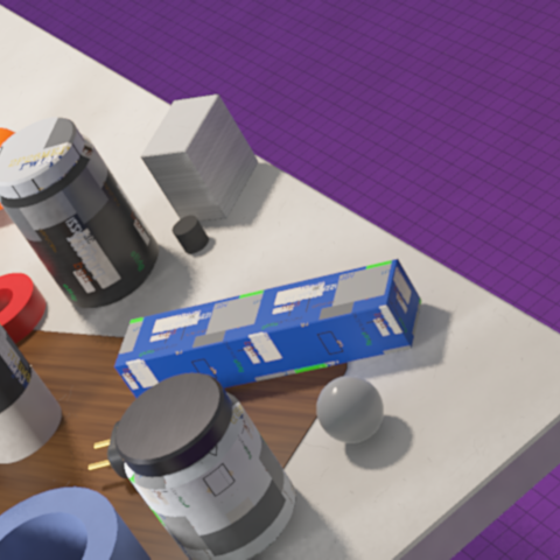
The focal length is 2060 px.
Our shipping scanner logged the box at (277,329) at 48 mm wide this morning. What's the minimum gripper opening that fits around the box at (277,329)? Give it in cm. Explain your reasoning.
True size ≈ 4.8 cm (given)
So the width is 4.8 cm.
